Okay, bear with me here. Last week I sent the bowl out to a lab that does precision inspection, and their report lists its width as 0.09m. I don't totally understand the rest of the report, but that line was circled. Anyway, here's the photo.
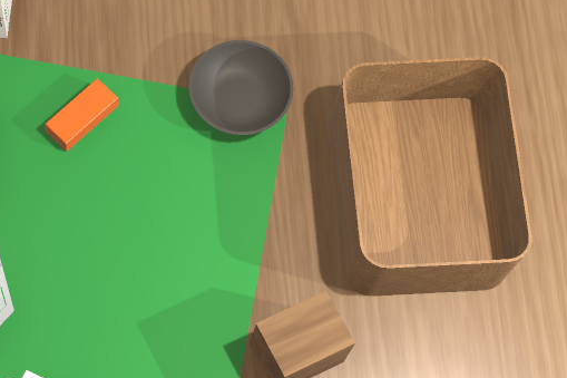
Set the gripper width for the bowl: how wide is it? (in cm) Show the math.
Physical size = 9.0 cm, as given
No estimate is needed, so the answer is 9.0 cm.
